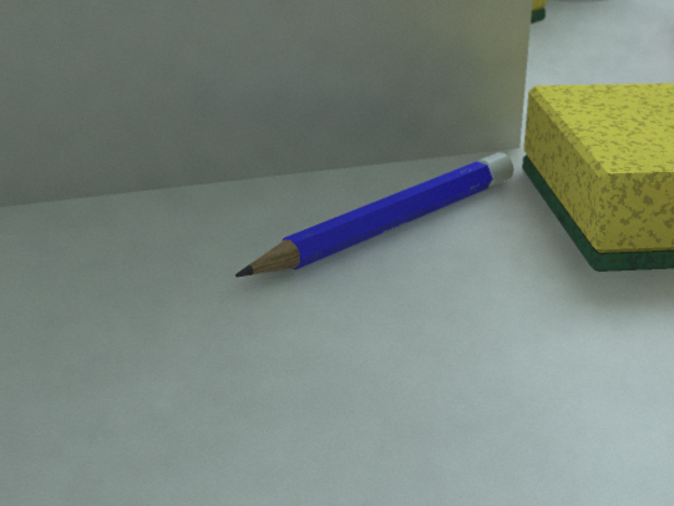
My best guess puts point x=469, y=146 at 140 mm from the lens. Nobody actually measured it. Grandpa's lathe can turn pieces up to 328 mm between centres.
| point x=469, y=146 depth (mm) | 508 |
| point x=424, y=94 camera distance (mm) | 493 |
